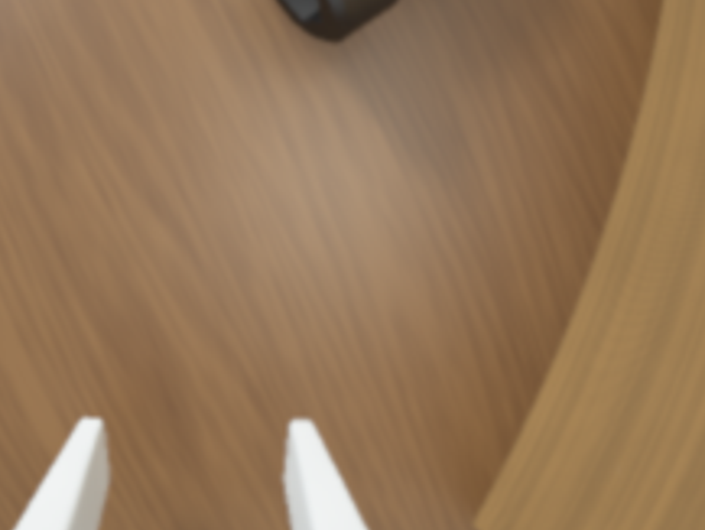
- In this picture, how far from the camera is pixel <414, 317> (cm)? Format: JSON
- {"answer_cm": 12.6}
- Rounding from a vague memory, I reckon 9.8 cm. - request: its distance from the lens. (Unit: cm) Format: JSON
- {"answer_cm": 12.6}
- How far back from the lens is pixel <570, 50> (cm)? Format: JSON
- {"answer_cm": 13.8}
